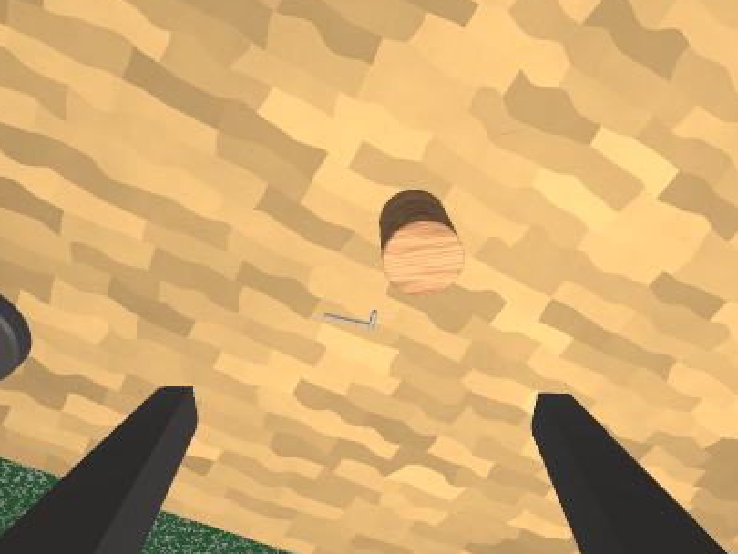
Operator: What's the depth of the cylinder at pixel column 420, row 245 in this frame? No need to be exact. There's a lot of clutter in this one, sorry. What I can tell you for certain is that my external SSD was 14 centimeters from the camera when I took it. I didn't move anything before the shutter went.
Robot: 31 centimeters.
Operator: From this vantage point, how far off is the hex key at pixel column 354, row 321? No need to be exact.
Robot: 41 centimeters.
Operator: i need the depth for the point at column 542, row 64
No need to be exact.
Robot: 34 centimeters.
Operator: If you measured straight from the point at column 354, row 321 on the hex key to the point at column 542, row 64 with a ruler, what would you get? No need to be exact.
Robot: 23 centimeters.
